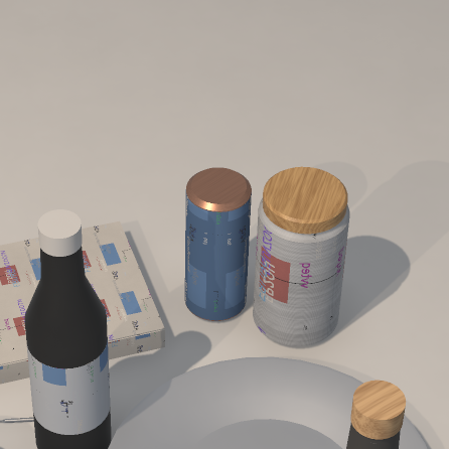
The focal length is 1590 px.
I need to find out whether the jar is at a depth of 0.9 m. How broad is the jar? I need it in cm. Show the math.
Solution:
Depth ≈ 128.3 cm
Opposite edges: (256, 252), (344, 260)
Size in pixels = √((344 − 256)² + (260 − 252)²) = 88 px
Physical size = depth × size in pixels ÷ focal length = 128.3 × 88 ÷ 1590 = 7.1 cm
